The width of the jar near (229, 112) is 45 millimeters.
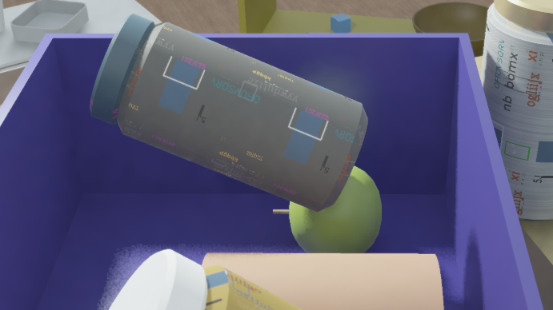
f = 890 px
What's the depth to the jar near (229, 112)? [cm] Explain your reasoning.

Physical span = 4.5 cm (as stated)
Endpoints: (206, 167), (250, 57)
Span in the image = sqrt((250 - 206)^2 + (167 - 57)^2) = 118 px
Depth = focal length * physical span / span in the image = 890 * 4.5 / 118 = 33.9 cm
